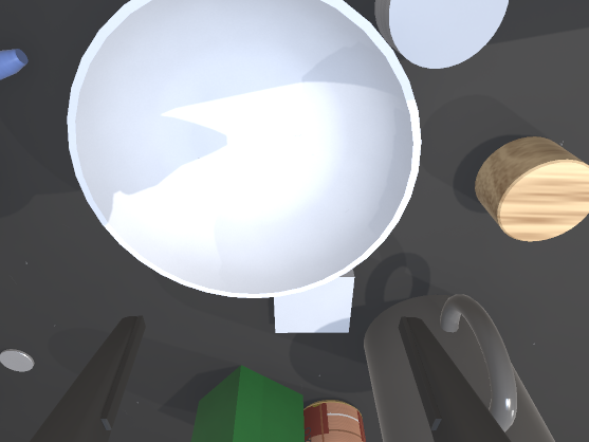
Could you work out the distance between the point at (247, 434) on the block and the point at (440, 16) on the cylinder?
It comes to 25.1 cm.
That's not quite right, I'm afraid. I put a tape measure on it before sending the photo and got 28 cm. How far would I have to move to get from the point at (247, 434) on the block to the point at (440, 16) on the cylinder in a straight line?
28 cm, going by the figure you gave.
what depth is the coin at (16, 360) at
The depth is 31.3 cm.
